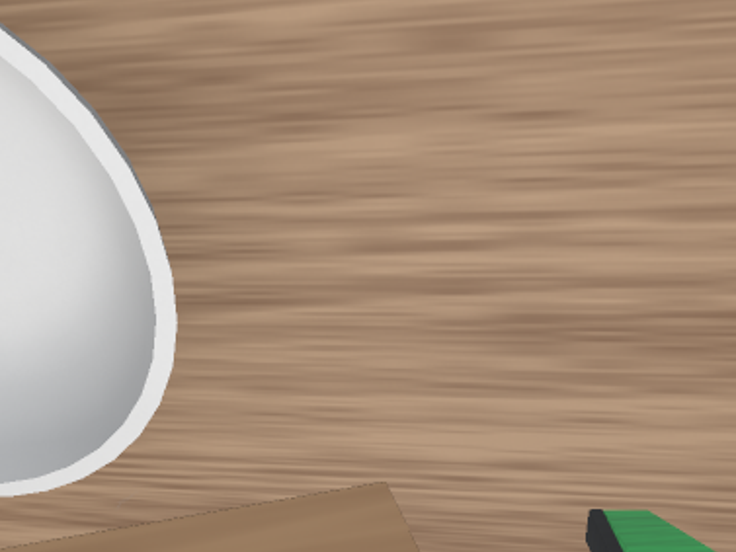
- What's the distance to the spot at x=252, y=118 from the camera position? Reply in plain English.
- In camera coordinates, the spot at x=252, y=118 has a depth of 121 millimetres.
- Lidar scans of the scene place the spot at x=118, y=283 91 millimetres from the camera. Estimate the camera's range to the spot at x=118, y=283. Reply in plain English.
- The depth of the spot at x=118, y=283 is 91 millimetres.
